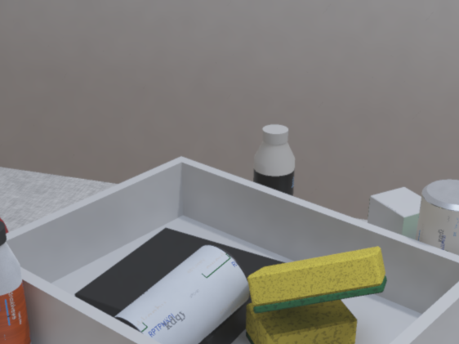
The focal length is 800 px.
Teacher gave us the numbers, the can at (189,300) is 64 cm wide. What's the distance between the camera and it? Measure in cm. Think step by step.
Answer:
64 cm can't be right, so I'll go by the picture.
Actual size ~ 6.4 cm
Edges: (165, 276), (210, 332)
Size in pixels = sqrt((210 - 165)**2 + (332 - 276)**2) = 72 px
Distance from the camera = focal length * actual size / size in pixels = 800 * 6.4 / 72 = 71.1 cm
